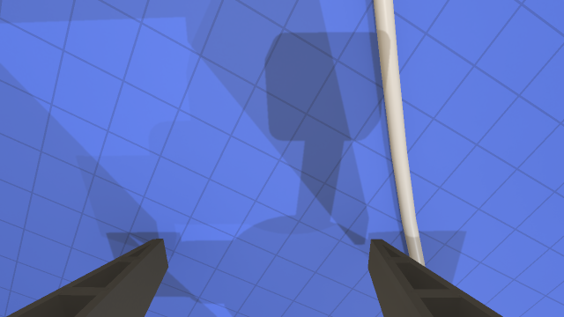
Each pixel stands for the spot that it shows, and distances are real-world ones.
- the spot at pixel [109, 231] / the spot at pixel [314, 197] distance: 0.092 metres
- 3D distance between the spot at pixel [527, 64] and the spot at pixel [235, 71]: 0.1 metres
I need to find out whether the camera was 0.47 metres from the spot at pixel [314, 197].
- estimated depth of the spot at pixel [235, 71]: 0.093 metres
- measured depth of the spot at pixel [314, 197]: 0.11 metres
